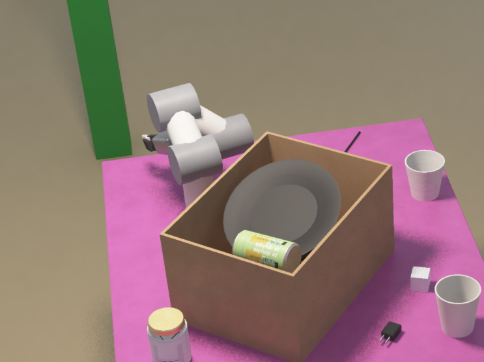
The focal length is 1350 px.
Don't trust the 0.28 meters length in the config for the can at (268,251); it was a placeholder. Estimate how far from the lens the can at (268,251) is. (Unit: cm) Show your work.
Real size ≈ 13.4 cm
Edge pixels: (234, 240), (300, 260)
Apparent size = √((300 − 234)² + (260 − 240)²) = 69 px
Depth = focal length × real size / apparent size = 1350 × 13.4 / 69 = 262.2 cm
